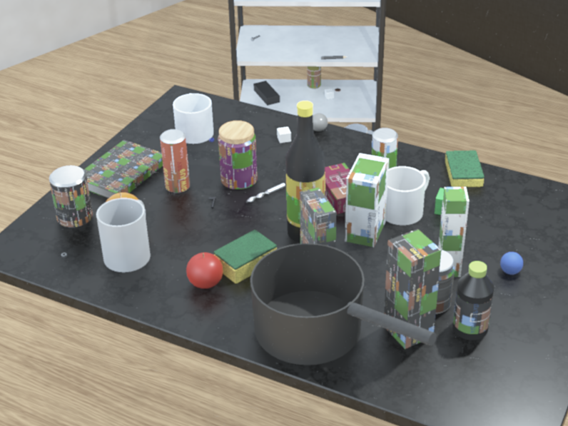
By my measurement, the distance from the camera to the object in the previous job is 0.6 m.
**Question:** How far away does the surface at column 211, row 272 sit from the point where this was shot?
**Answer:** I'd estimate 1.9 m.

